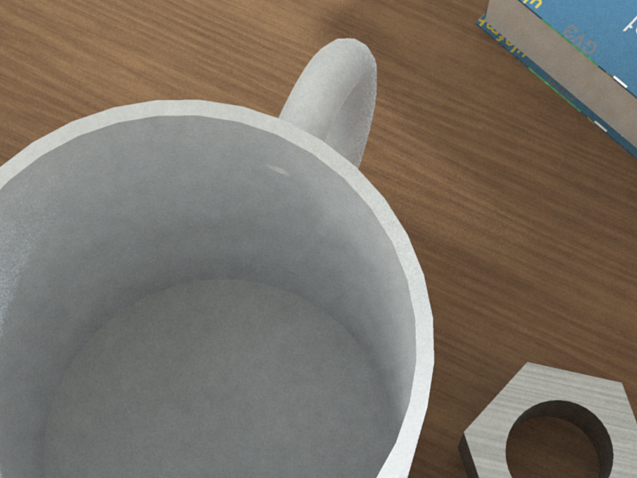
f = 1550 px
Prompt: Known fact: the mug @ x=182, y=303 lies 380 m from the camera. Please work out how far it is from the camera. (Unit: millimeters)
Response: Roughly 379 mm. The 380 m figure must have the wrong number or unit.

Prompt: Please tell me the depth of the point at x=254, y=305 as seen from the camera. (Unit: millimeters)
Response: 379 mm

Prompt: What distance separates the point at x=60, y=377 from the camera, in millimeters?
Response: 372 mm

